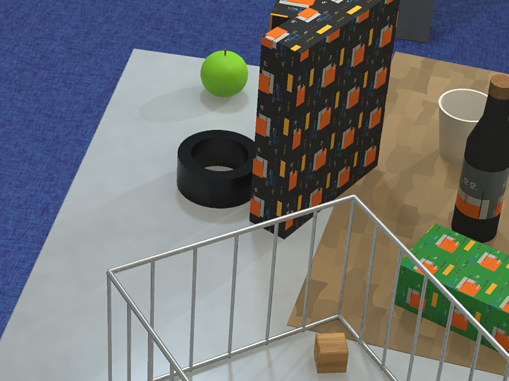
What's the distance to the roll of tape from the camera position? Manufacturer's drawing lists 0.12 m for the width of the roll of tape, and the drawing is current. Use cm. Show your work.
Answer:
Actual size ≈ 12.0 cm (your figure)
Opposite edges: (177, 166), (252, 171)
Size in the image = √((252 - 177)² + (171 - 166)²) = 75 px
Focal length ≈ 1400 px
Distance from the camera = focal length · actual size / size in the image = 1400 · 12.0 / 75 = 224.0 cm
